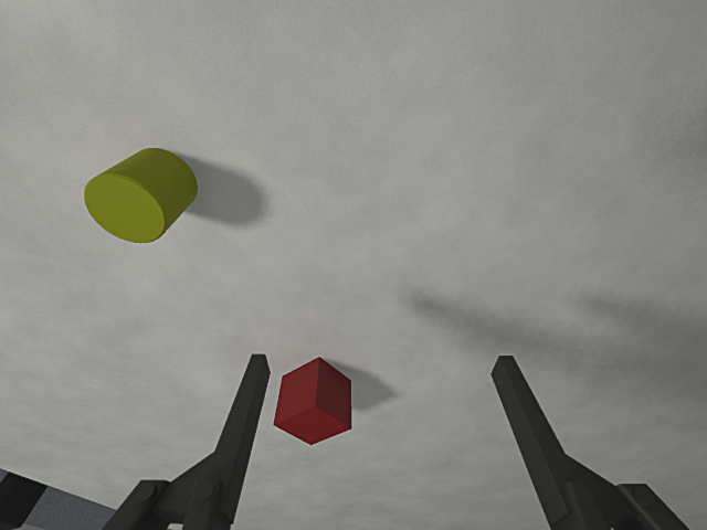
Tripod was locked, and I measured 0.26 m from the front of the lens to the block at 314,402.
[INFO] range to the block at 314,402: 0.26 m
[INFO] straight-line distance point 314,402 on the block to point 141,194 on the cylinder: 0.194 m
